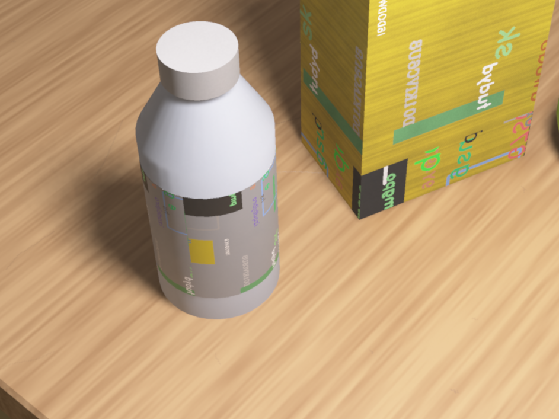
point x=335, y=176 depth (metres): 0.517
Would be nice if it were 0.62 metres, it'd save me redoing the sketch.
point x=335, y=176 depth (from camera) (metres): 0.517
